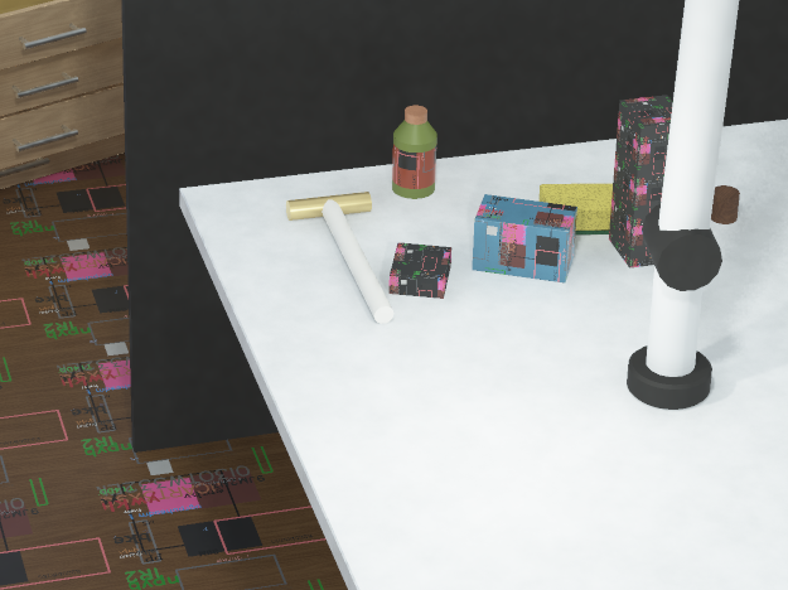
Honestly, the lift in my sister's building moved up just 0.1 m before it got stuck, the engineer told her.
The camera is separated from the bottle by 3.56 m.
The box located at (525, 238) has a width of 0.13 m.
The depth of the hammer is 3.43 m.
